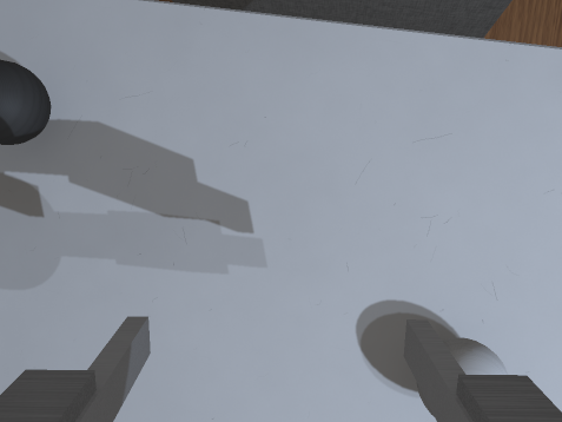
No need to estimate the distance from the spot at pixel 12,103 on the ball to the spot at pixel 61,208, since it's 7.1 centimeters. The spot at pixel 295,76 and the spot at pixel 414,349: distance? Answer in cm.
18.2 centimeters
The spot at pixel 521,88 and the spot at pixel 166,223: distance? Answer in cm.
23 centimeters
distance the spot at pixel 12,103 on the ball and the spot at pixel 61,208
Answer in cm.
7.1 centimeters
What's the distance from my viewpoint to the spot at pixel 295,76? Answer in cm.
28.2 centimeters
